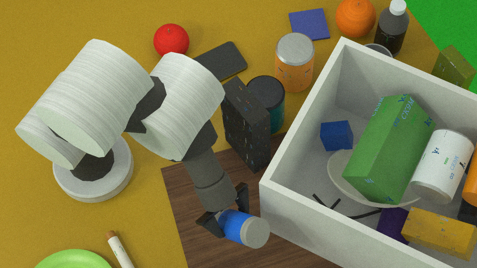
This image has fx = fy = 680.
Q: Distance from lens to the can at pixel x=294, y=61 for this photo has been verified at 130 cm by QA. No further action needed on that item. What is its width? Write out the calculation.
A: Depth ≈ 130.0 cm (as stated)
Endpoints: (275, 62), (313, 62)
Apparent size = 313 - 275 = 38 px
True size = depth * apparent size / focal length = 130.0 * 38 / 680 = 7.3 cm
